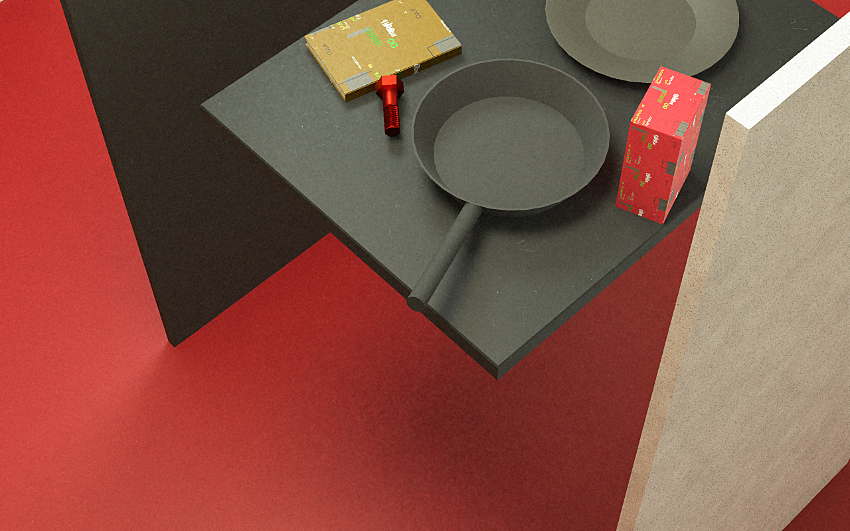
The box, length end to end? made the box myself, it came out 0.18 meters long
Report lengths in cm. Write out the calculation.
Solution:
Real size = 18.0 cm (your figure)
Answer: 18.0 cm
